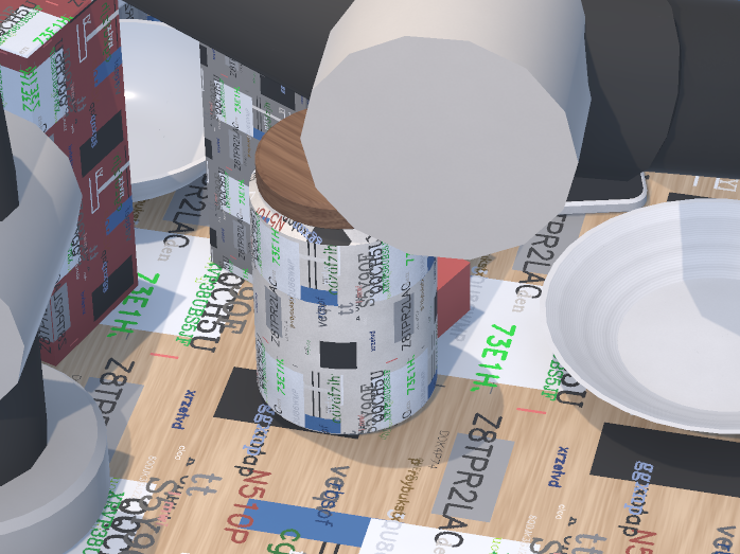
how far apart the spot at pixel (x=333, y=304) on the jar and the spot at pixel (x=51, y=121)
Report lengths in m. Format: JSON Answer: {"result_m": 0.16}
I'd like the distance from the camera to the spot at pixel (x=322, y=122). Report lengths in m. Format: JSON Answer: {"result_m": 1.21}
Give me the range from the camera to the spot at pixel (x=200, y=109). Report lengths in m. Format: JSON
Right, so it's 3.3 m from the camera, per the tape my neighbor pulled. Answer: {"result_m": 3.3}
